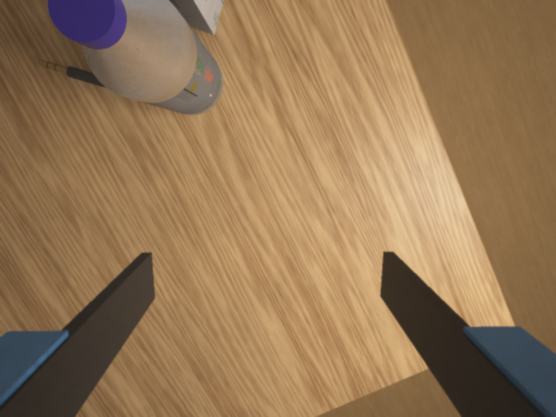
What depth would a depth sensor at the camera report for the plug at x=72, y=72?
Depth: 356 millimetres.
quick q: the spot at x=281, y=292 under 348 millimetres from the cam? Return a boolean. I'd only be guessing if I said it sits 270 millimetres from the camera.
False
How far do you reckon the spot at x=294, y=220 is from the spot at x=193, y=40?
I get 215 millimetres.
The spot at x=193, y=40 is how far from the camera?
Maybe 237 millimetres.
